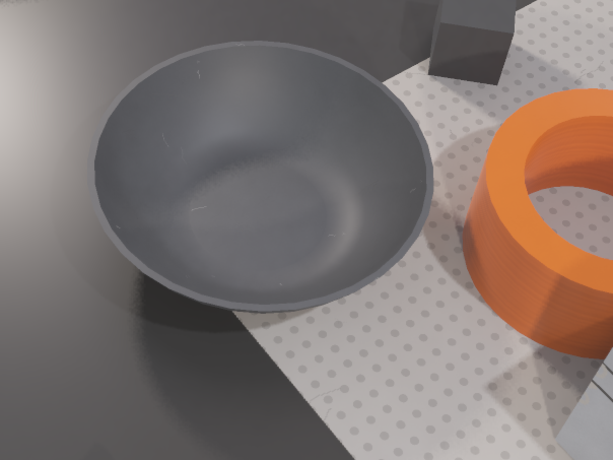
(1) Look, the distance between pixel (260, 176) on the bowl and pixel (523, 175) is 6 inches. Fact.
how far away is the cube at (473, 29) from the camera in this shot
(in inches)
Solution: 26.2 inches
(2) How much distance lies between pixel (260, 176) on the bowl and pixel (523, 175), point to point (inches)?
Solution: 6 inches
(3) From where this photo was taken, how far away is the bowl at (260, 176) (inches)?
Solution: 25 inches
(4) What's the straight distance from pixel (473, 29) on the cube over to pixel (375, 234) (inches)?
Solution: 6 inches
